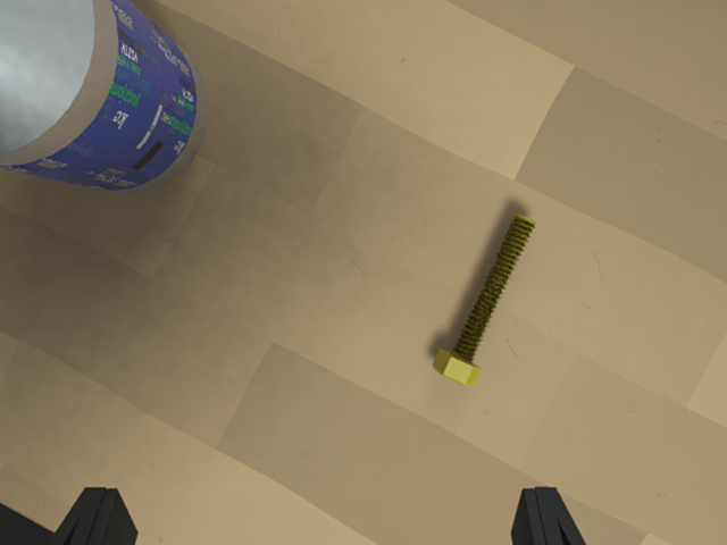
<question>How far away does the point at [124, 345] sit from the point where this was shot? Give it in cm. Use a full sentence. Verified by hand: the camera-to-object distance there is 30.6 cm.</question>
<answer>The point at [124, 345] has a depth from the camera of 30.6 cm.</answer>
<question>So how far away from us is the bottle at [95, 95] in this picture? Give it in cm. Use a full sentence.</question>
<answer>Measured from the camera, the bottle at [95, 95] is 20.3 cm away.</answer>
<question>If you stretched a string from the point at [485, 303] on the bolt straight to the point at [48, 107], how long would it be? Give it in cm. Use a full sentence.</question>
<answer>Measured in 3D, the distance from the point at [485, 303] on the bolt to the point at [48, 107] is 18.1 cm.</answer>
